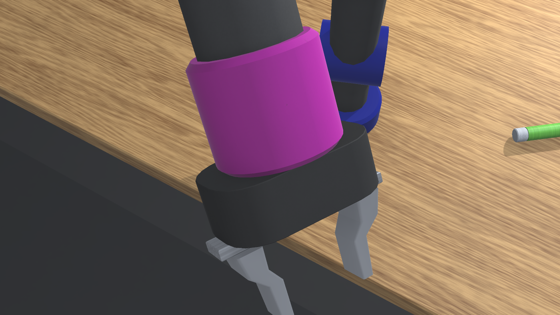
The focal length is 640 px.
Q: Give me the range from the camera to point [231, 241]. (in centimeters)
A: About 28.7cm
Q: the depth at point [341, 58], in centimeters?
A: About 65.9cm
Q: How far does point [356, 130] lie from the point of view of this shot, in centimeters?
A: About 30.5cm
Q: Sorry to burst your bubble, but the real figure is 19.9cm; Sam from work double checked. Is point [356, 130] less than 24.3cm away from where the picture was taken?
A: Yep
